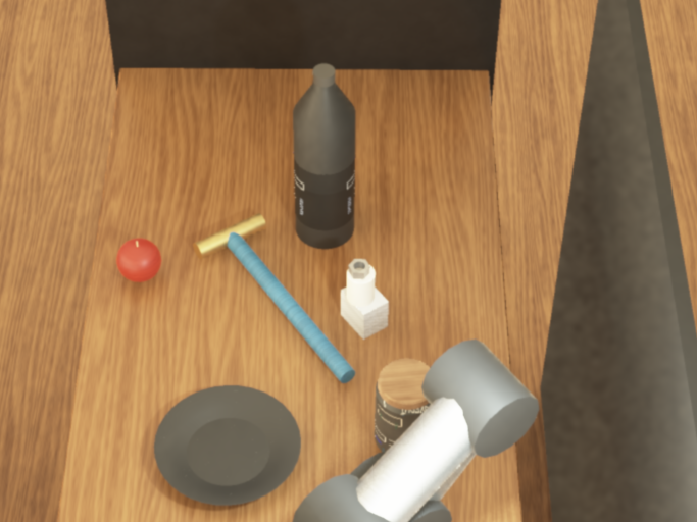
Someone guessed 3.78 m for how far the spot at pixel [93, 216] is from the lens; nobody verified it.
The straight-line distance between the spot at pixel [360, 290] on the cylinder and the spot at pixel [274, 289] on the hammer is 0.15 m.
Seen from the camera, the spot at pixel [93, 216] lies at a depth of 3.75 m.
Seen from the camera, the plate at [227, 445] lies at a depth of 2.27 m.
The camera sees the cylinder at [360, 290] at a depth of 2.34 m.
